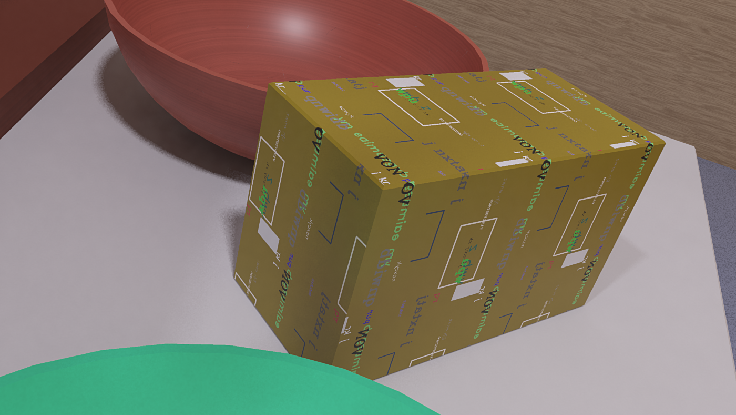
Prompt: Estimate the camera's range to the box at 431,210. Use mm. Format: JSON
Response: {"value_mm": 203}

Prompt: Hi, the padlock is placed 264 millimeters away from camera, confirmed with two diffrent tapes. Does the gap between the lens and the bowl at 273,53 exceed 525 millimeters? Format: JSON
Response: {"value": false}

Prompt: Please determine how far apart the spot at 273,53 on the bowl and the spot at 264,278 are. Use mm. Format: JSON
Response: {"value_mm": 200}

